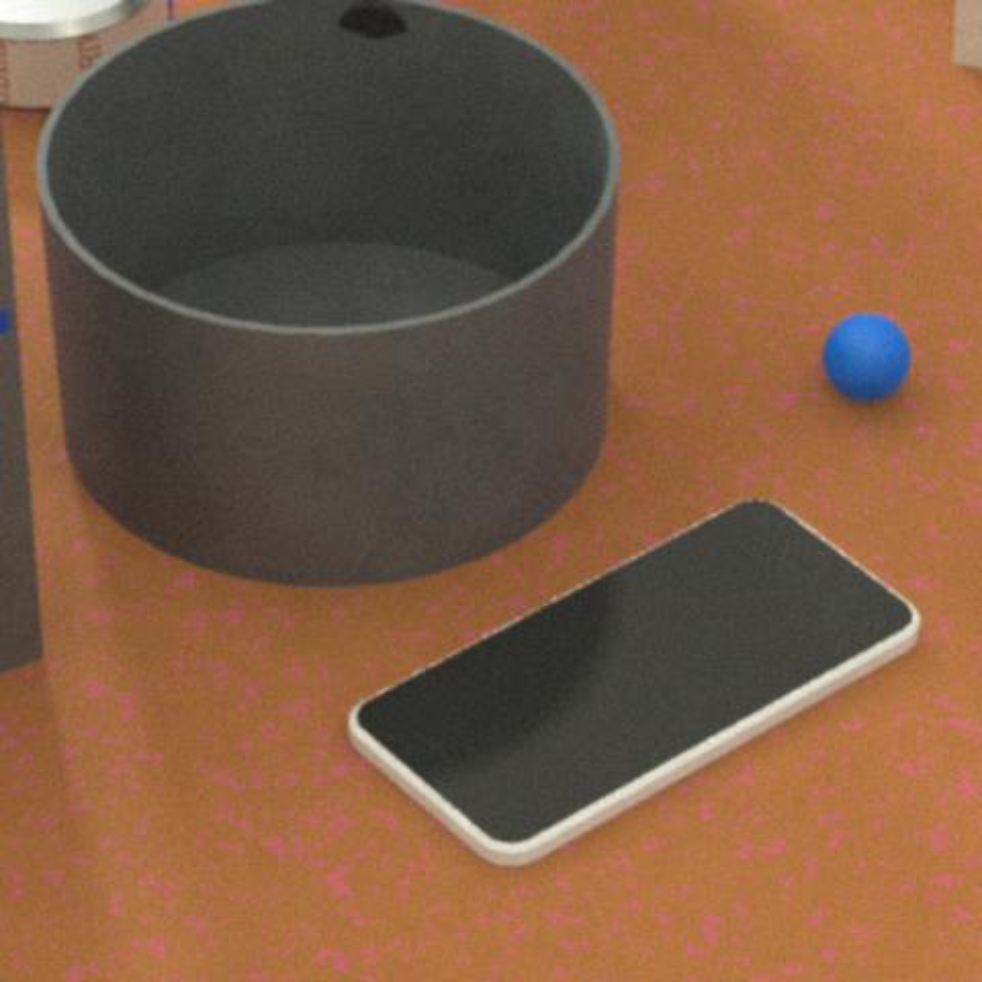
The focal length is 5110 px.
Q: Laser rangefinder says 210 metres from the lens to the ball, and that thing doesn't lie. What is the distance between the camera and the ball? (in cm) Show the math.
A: 210 metres can't be right, so I'll go by the picture.
True size ≈ 2.6 cm
Edge pixels: (823, 356), (909, 356)
Size in the image = 909 - 823 = 86 px
Depth = focal length * true size / size in the image = 5110 * 2.6 / 86 = 154.5 cm
